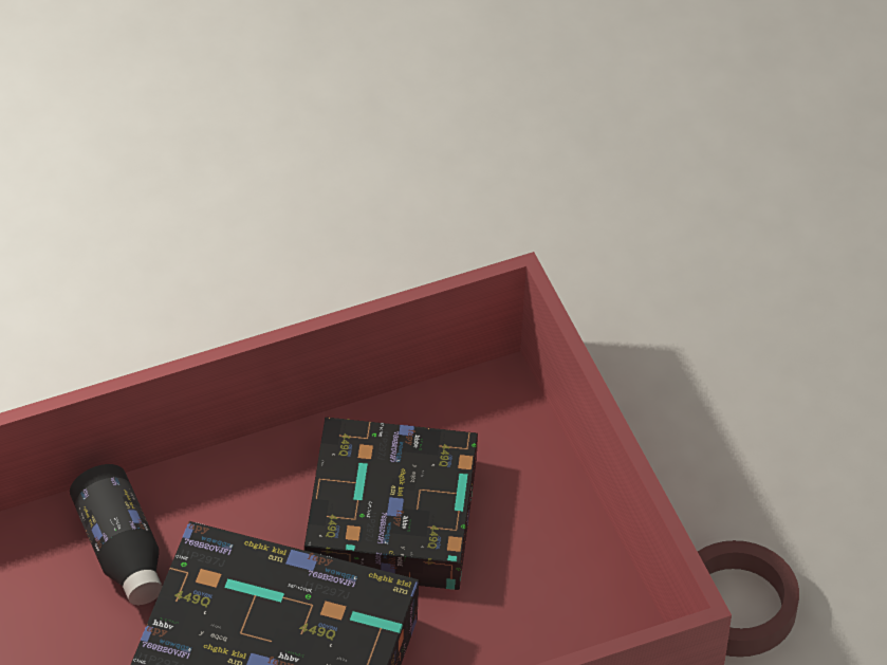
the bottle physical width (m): 0.05
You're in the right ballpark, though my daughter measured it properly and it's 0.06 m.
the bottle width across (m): 0.06
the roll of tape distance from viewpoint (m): 3.91
